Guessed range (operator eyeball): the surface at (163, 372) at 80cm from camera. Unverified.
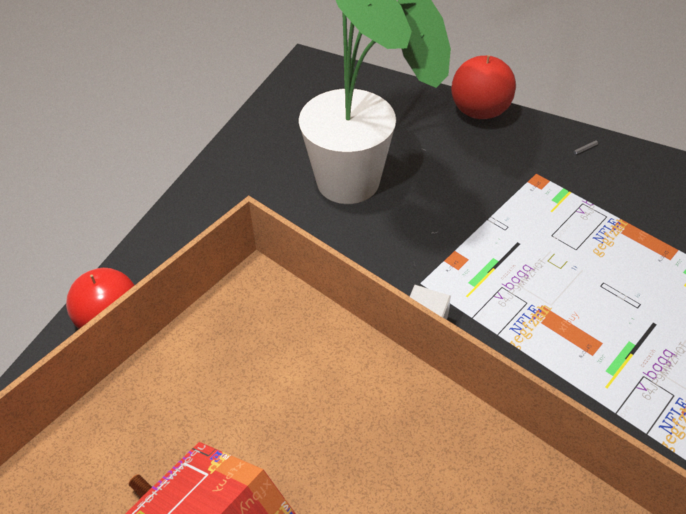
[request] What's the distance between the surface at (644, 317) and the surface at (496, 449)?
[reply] 21cm.
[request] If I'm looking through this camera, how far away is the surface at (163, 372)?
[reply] 68.7cm.
